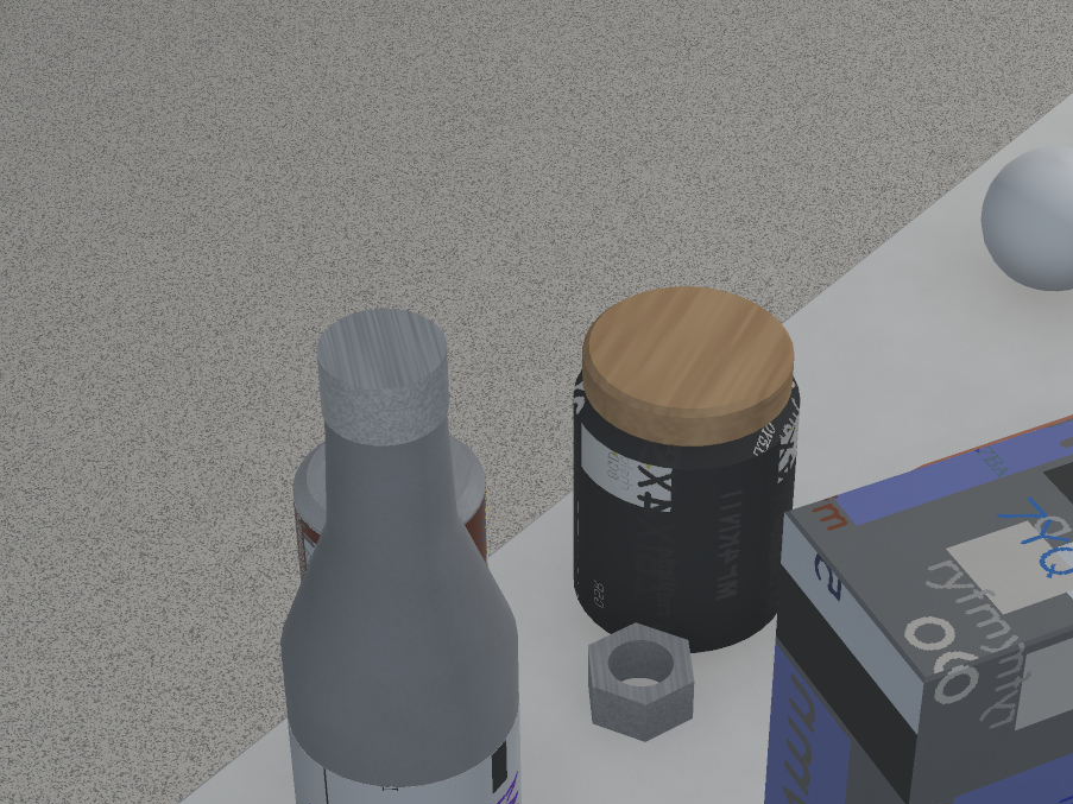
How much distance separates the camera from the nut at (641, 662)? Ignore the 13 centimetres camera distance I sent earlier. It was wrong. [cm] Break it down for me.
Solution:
Actual span ~ 3.3 cm
Opposite edges: (588, 682), (693, 682)
Apparent span = 693 - 588 = 105 px
Focal length ~ 2620 px
Depth = focal length * actual span / apparent span = 2620 * 3.3 / 105 = 82.3 cm
